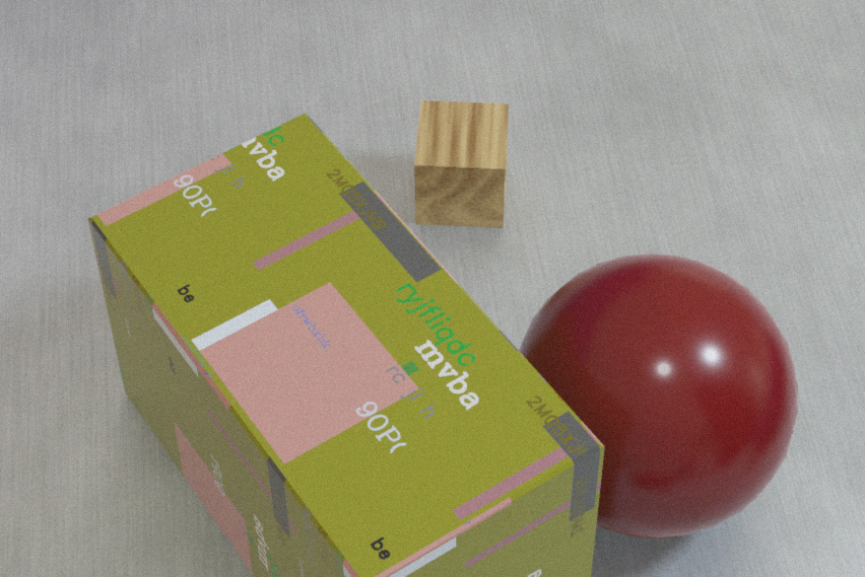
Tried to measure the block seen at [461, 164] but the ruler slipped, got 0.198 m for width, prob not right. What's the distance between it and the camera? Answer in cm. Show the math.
Actual size ≈ 2.6 cm
Edge pixels: (414, 161), (505, 166)
Size in pixels = √((505 − 414)² + (166 − 161)²) = 91 px
Focal length ≈ 1920 px
Depth = focal length × actual size ÷ size in pixels = 1920 × 2.6 ÷ 91 = 54.9 cm
